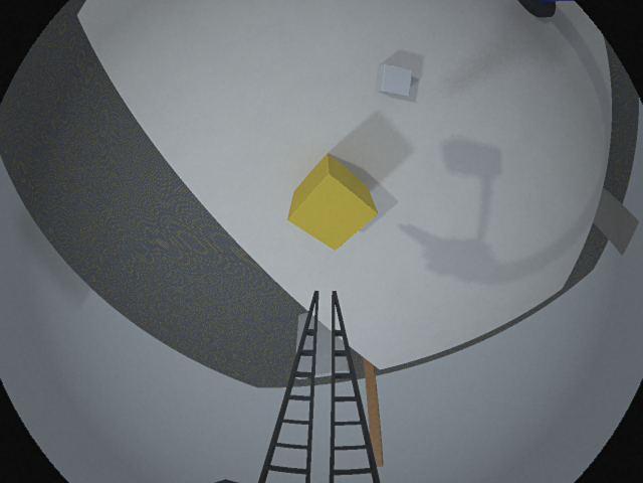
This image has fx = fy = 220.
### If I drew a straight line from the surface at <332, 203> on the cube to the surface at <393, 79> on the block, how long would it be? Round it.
13 cm

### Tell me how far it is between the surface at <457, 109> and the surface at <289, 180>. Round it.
22 cm

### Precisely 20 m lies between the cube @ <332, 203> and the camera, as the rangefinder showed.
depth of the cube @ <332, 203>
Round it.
About 20 cm, going by the photo. Is 20 m a typo?

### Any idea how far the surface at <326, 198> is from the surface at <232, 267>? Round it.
165 cm

